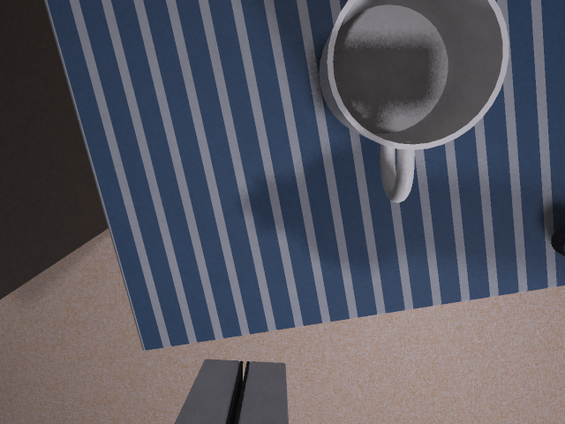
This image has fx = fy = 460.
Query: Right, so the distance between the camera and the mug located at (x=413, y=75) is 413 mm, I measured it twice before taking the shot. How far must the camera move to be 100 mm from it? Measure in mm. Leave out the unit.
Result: 313
